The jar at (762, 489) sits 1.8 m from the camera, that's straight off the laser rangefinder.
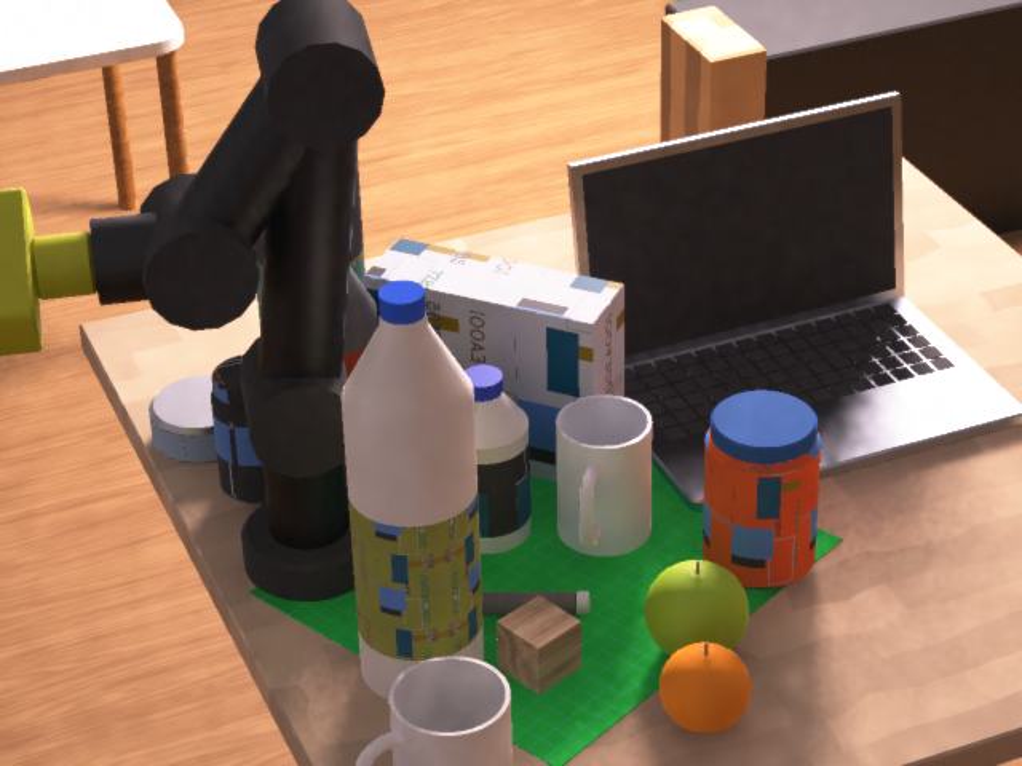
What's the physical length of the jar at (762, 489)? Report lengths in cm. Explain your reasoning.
Depth = 180.0 cm (from the question)
Endpoints: (759, 588), (763, 392)
Span in pixels = √((763 - 759)² + (588 - 392)²) = 196 px
Focal length ≈ 2460 px
True span = depth × span in pixels / focal length = 180.0 × 196 / 2460 = 14.3 cm
